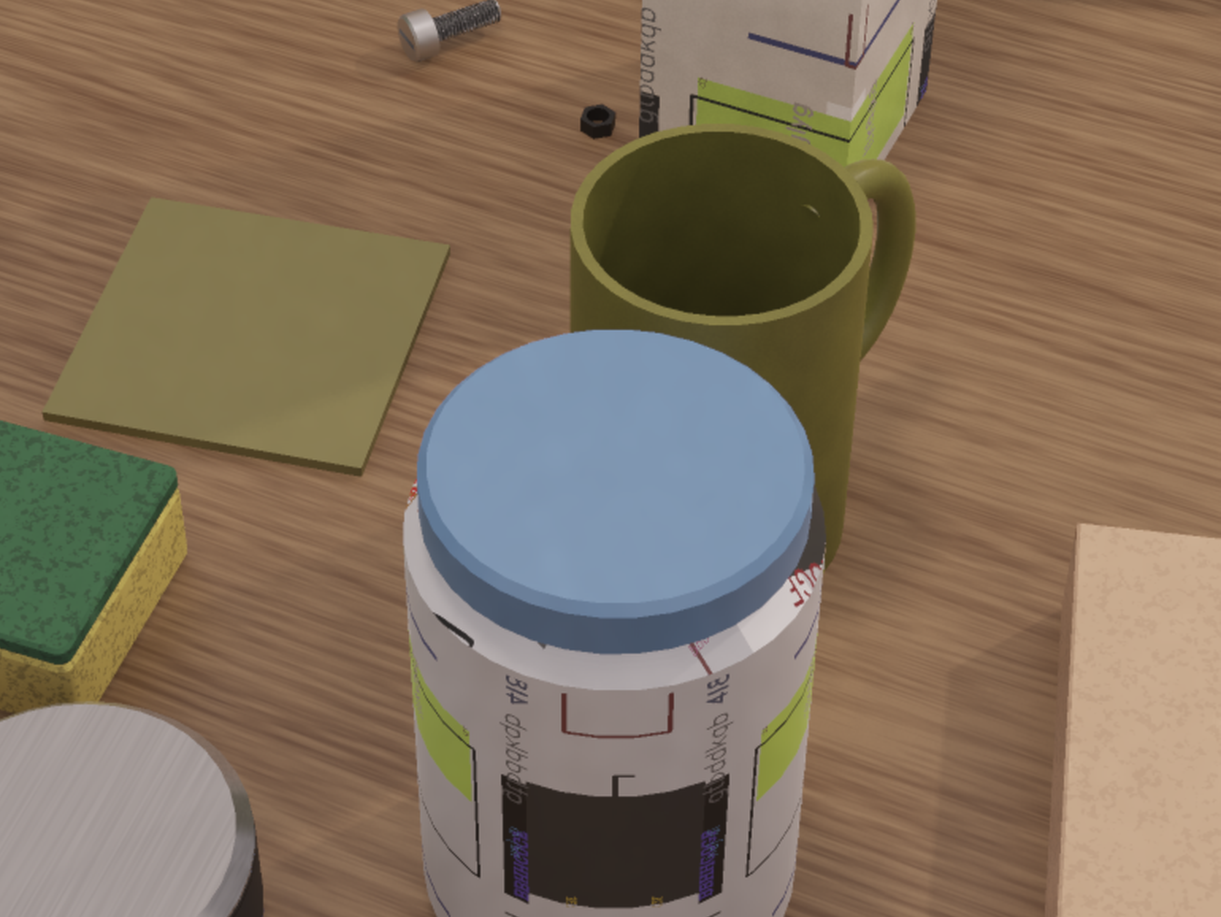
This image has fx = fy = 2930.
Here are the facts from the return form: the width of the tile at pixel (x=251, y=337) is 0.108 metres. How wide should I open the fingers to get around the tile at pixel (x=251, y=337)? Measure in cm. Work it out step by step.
Real size ≈ 10.8 cm (from the question)
There's nothing to calculate: the width is 10.8 cm.
